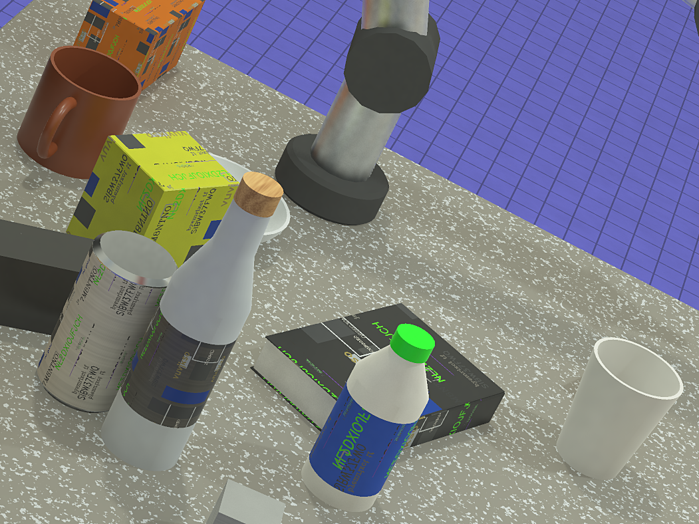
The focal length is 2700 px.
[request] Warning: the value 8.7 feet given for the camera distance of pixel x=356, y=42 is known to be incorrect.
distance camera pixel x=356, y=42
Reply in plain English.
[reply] Roughly 7.5 feet.
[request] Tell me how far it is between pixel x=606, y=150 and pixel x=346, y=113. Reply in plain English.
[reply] About 7 feet.
